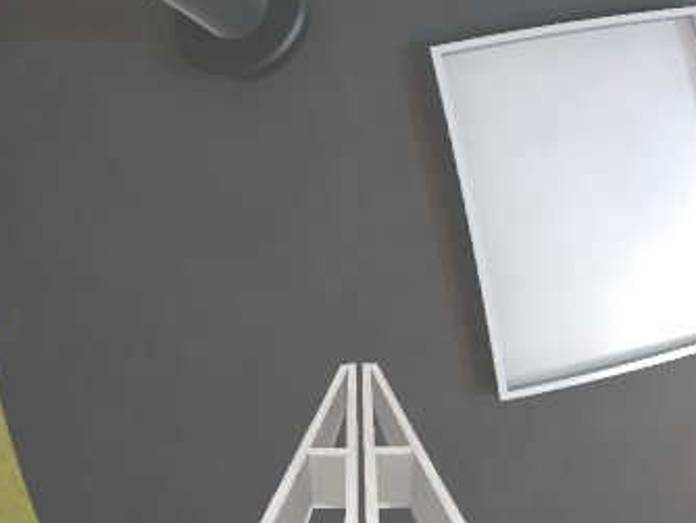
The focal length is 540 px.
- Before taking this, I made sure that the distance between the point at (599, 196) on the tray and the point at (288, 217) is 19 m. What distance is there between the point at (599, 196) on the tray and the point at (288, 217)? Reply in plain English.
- 19 m can't be right. It looks like about 19 cm.
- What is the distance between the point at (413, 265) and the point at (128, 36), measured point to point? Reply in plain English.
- That's roughly 25.4 cm.
